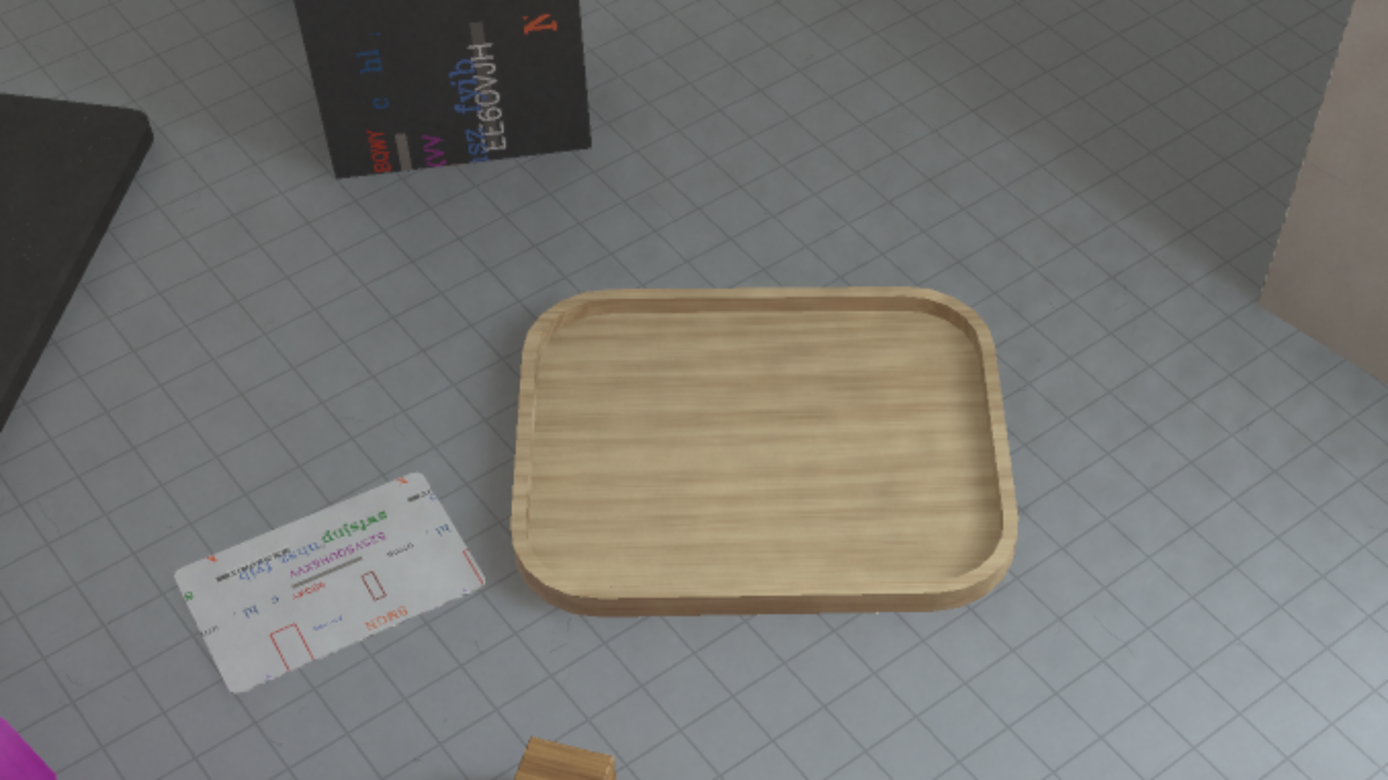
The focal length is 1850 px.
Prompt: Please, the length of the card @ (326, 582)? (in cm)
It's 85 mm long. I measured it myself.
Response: 8.5 centimetres end to end.

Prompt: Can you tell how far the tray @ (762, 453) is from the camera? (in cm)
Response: It's 62.4 centimetres away.

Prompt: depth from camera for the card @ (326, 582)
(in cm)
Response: Depth: 59 centimetres.

